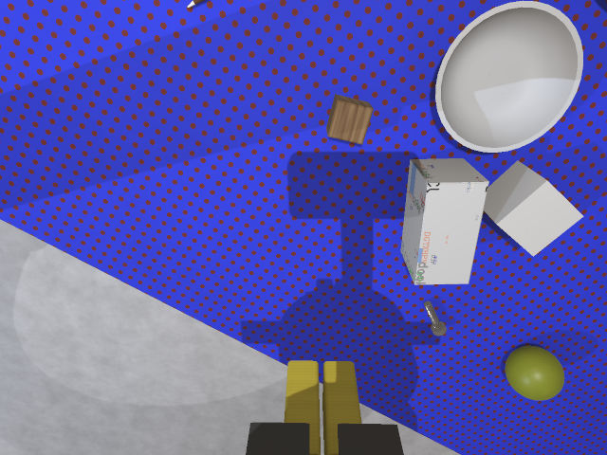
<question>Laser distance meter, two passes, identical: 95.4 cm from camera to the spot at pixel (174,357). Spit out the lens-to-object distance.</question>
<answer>95.4 cm</answer>
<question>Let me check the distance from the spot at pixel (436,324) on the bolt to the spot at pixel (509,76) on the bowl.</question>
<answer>15 cm</answer>
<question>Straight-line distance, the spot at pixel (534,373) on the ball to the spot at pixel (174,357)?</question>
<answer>86.2 cm</answer>
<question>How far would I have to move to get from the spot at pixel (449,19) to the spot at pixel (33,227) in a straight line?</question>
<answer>24.6 cm</answer>
